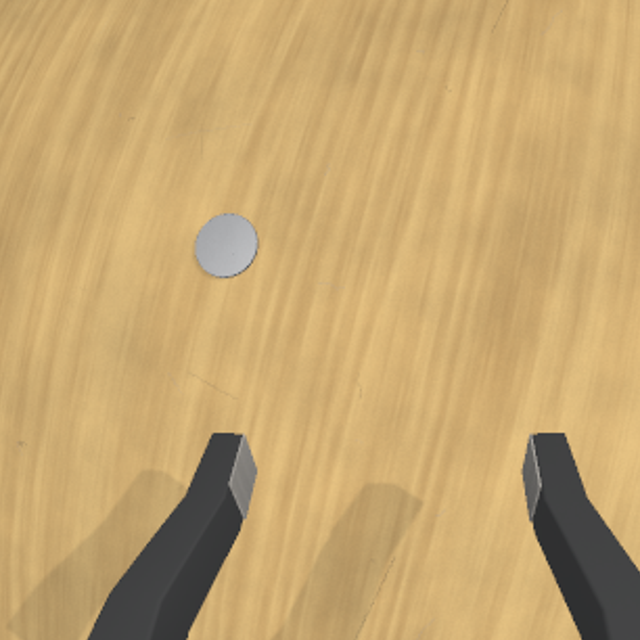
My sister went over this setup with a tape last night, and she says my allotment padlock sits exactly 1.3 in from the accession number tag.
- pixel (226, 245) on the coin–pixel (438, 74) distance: 4 in
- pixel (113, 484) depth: 8 in
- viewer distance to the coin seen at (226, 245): 8 in
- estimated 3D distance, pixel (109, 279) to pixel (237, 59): 4 in
